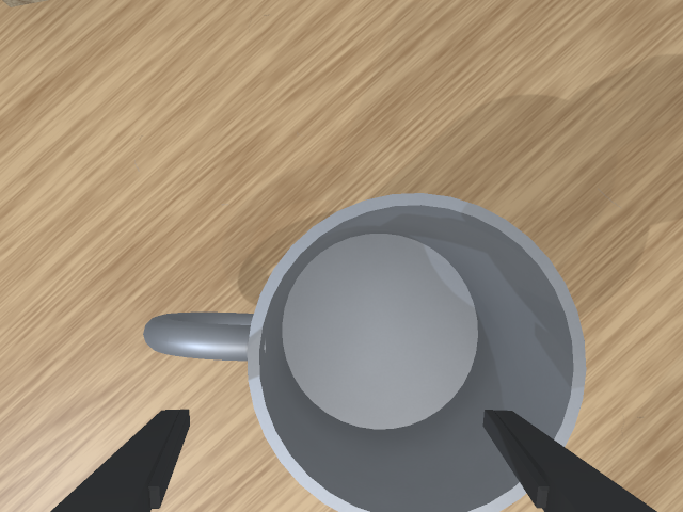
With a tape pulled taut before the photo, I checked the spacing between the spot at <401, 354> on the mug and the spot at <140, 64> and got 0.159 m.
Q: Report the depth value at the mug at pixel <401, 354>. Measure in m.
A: 0.212
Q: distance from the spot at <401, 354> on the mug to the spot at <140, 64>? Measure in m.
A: 0.159
